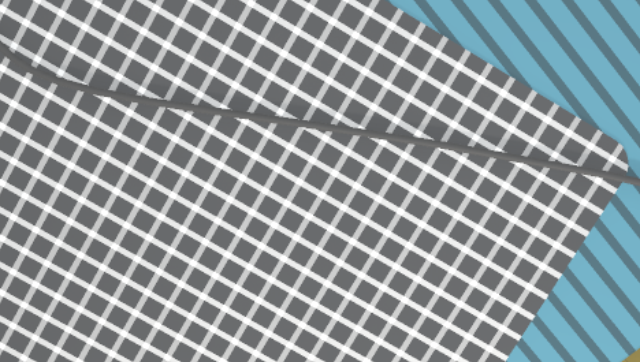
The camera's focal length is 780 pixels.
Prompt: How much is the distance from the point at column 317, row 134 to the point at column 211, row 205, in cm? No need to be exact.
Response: about 6 cm

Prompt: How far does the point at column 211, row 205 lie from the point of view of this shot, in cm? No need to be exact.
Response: about 39 cm

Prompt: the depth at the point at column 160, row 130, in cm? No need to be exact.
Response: about 38 cm

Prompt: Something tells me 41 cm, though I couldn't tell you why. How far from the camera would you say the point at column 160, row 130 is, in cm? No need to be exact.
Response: about 38 cm

